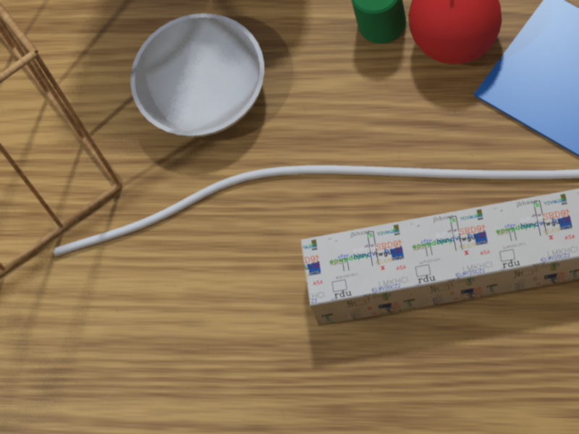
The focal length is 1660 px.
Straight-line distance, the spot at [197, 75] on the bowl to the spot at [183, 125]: 4 centimeters.
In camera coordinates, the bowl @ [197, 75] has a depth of 114 centimeters.
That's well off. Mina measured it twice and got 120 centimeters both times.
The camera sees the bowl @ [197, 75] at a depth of 120 centimeters.
